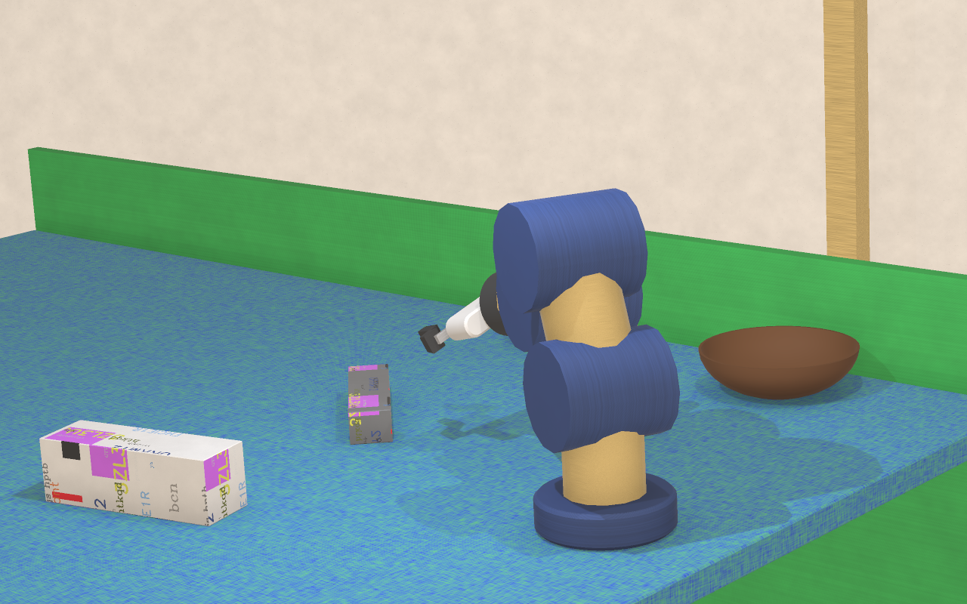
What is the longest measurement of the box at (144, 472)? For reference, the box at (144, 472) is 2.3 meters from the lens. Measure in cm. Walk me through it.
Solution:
Distance ≈ 230.0 cm (given)
Edge pixels: (42, 459), (245, 486)
Apparent size = √((245 − 42)² + (486 − 459)²) = 205 px
Focal length ≈ 2290 px
Actual size = distance × apparent size ÷ focal length = 230.0 × 205 ÷ 2290 = 20.6 cm
